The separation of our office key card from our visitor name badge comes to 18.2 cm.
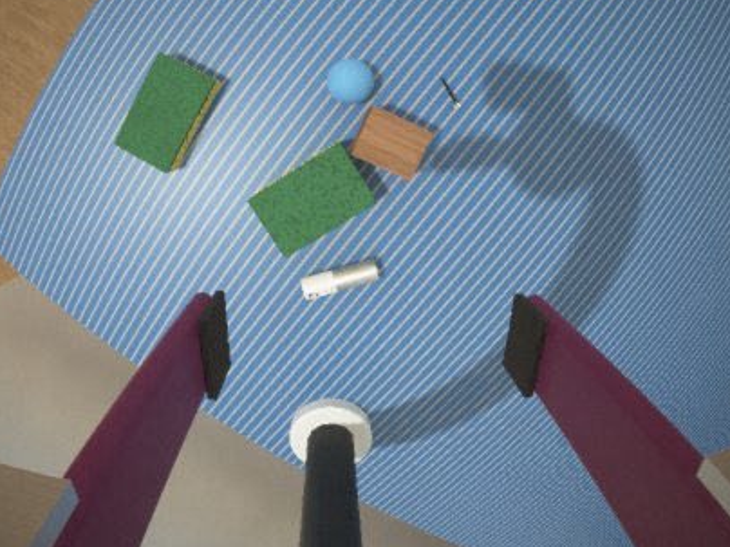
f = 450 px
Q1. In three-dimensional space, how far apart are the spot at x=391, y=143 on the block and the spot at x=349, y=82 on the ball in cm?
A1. 6 cm.

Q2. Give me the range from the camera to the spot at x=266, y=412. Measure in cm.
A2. 47.1 cm.

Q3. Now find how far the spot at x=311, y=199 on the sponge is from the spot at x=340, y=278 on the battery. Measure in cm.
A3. 8.2 cm.

